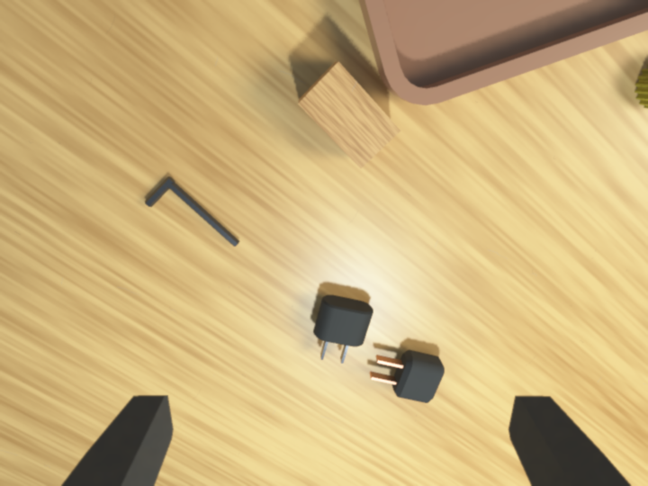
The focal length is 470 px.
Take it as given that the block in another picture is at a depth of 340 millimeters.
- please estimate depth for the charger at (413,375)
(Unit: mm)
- About 282 millimeters from the camera.
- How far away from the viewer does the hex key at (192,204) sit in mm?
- The depth is 252 millimeters.
